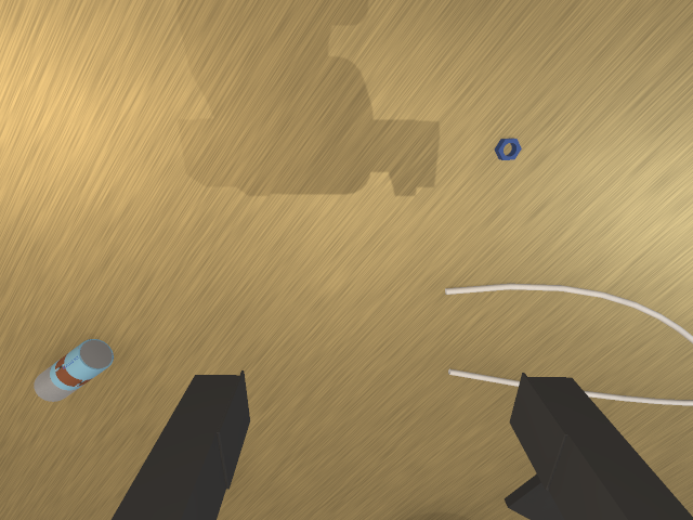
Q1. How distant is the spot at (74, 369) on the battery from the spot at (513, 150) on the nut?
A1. Somewhere around 340 millimetres.

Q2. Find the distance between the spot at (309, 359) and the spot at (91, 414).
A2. 196 millimetres or so.

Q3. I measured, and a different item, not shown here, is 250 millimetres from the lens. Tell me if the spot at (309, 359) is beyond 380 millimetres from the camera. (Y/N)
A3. N

